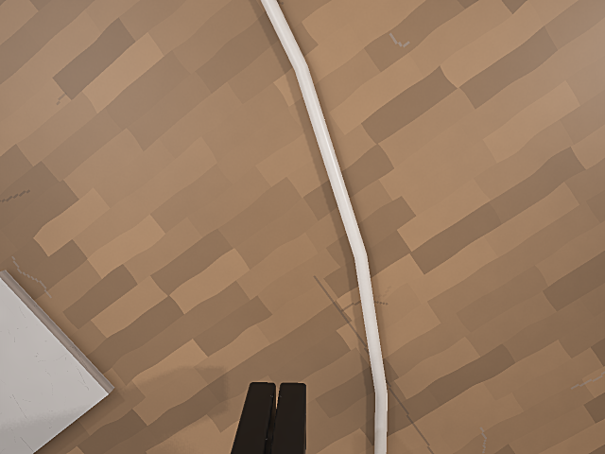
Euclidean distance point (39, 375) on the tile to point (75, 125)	0.092 m.
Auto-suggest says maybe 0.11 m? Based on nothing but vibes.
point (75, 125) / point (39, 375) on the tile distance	0.092 m.
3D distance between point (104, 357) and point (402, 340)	0.11 m.
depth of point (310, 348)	0.142 m.
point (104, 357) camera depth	0.148 m.
